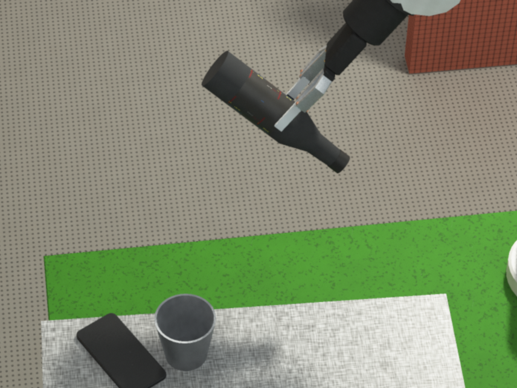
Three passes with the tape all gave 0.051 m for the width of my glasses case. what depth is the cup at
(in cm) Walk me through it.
True size ≈ 8.6 cm
Edges: (160, 340), (215, 322)
Size in pixels = √((215 - 160)² + (340 - 322)²) = 58 px
Focal length ≈ 1860 px
Depth = focal length · true size / size in pixels = 1860 · 8.6 / 58 = 275.8 cm
